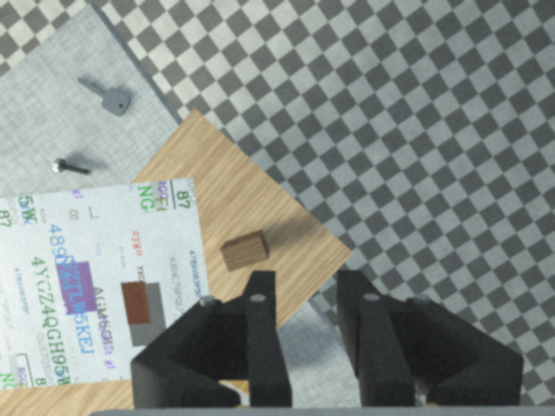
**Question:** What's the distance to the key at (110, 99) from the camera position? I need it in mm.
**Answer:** 359

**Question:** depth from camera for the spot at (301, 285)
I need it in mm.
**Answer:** 382

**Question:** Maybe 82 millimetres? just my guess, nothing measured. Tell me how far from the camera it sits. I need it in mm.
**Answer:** 382

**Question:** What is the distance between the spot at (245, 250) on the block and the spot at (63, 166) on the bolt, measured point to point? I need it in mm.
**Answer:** 198

